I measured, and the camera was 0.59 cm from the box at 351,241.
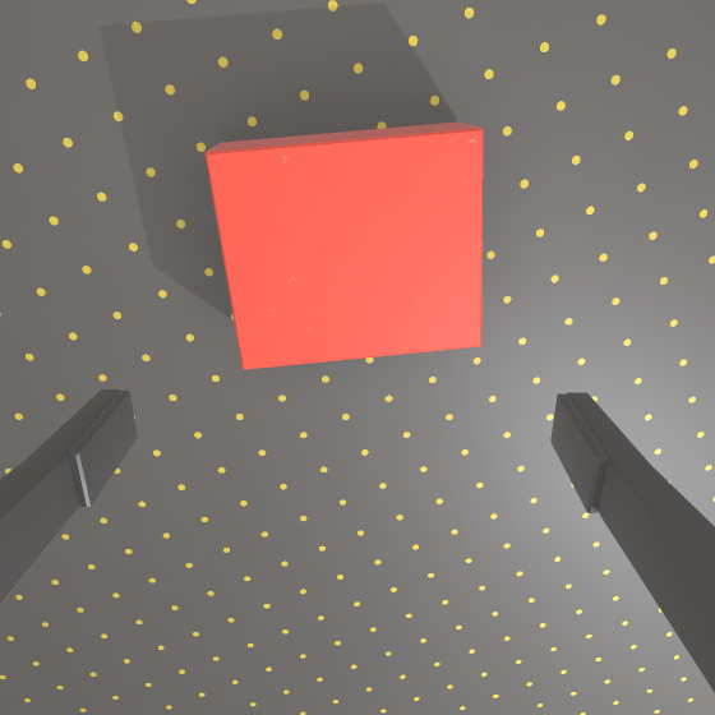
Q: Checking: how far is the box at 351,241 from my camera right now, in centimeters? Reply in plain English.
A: I think there's been a mix-up: it looks like 22.1 cm, not 0.59 cm.
